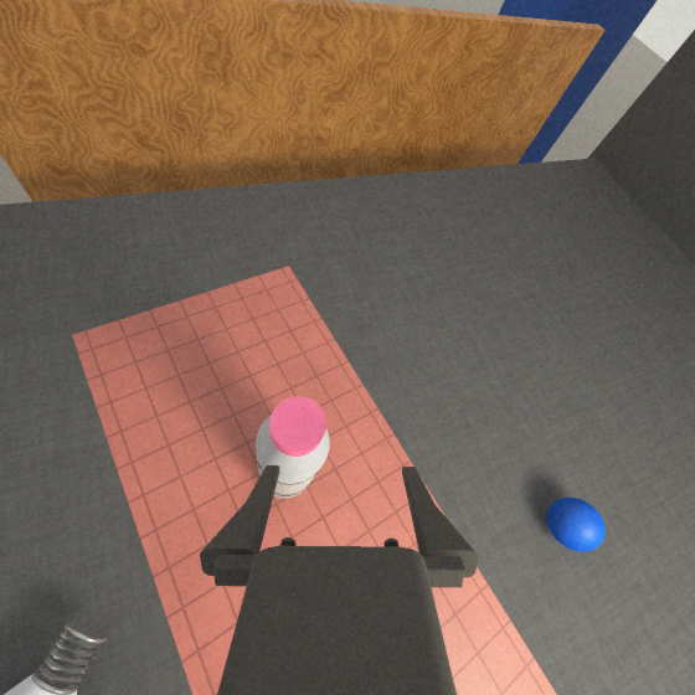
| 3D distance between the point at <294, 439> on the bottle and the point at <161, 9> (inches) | 20.4 |
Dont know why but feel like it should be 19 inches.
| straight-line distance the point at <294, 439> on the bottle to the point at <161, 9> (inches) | 20.4 |
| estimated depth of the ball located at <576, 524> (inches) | 11.9 |
